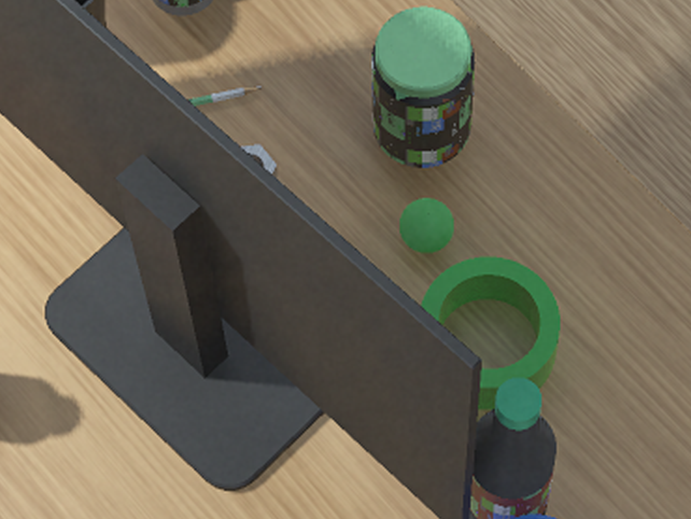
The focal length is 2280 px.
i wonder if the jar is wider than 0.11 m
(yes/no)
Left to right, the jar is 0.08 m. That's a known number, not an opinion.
No

